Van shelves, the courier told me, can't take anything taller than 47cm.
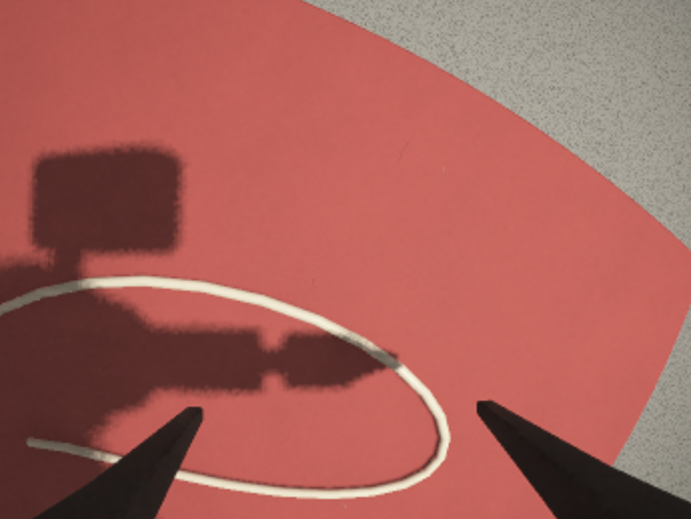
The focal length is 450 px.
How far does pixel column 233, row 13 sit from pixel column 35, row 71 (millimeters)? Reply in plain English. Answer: ~115 mm
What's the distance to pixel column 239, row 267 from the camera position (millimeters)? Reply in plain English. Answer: 207 mm, roughly.
